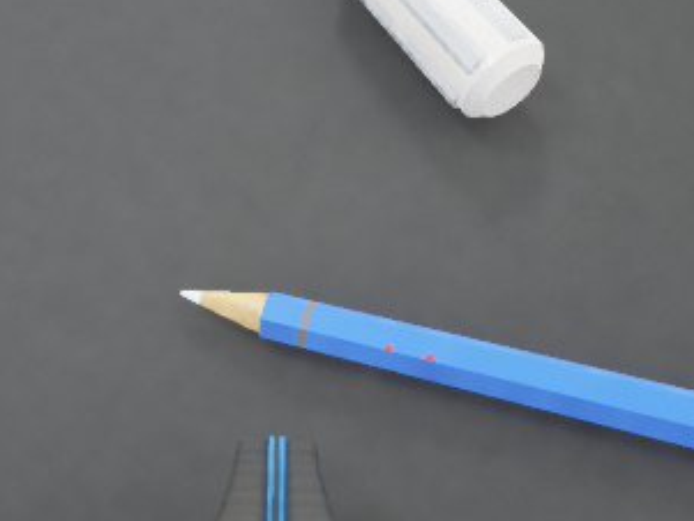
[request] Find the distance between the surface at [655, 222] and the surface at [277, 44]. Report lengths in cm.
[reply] 10.1 cm
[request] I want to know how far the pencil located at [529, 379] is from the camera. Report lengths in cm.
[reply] 13.3 cm
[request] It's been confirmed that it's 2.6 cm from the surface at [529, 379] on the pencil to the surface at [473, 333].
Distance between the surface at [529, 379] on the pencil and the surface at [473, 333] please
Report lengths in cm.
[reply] 2.6 cm
